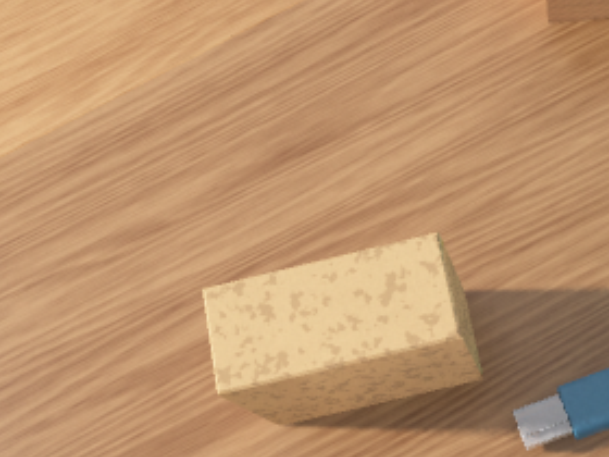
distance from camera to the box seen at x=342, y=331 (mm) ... 272
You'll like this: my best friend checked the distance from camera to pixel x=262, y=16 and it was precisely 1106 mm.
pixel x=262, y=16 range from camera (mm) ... 1106
